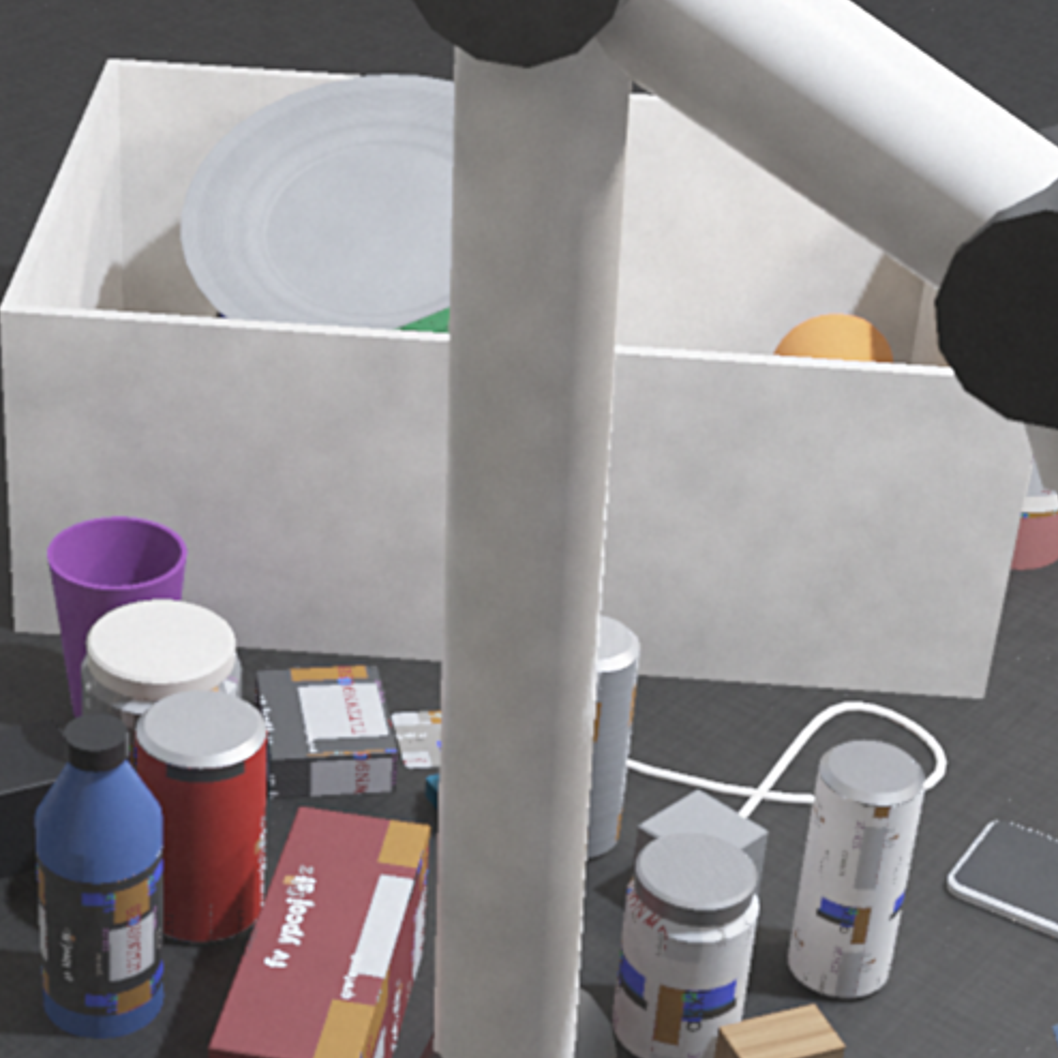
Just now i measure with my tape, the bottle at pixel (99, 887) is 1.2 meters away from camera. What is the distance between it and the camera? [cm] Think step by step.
Distance = 120.0 cm (your figure)
No estimate is needed, so the answer is 120.0 cm.
